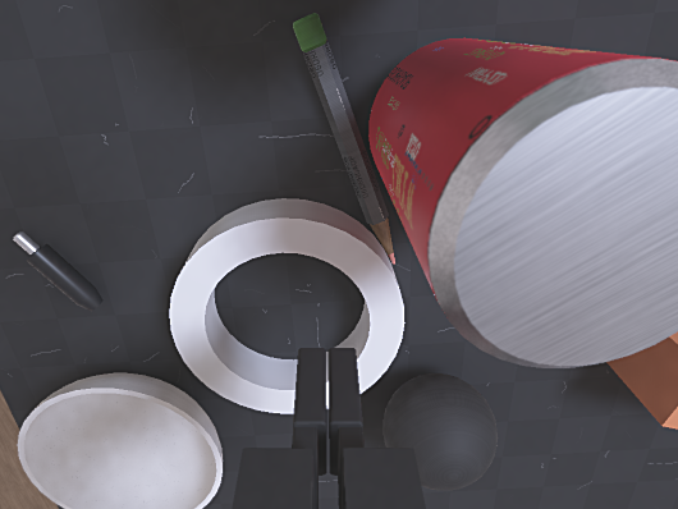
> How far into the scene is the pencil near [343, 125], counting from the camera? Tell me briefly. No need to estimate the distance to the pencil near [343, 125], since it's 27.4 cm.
Depth: 27.4 cm.
